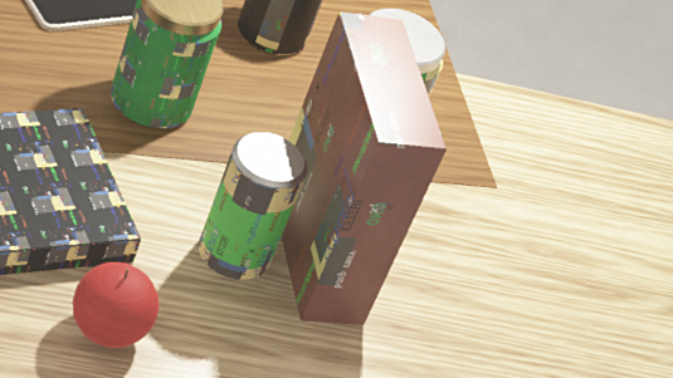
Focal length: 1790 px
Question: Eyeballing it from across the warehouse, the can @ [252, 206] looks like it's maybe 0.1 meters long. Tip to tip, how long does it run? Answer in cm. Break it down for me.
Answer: Depth ≈ 152.7 cm
Opposite edges: (225, 277), (278, 136)
Size in the image = √((278 - 225)² + (277 - 136)²) = 151 px
True size = depth · size in the image / focal length = 152.7 · 151 / 1790 = 12.9 cm
